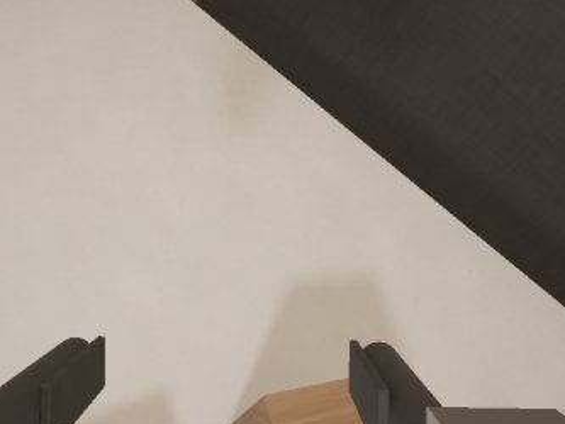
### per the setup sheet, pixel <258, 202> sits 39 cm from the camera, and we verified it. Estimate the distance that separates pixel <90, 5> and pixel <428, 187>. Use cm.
Straight line: 52 cm.

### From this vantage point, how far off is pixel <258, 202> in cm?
Using the given value, 39 cm.

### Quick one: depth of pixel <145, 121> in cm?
The depth is 39 cm.

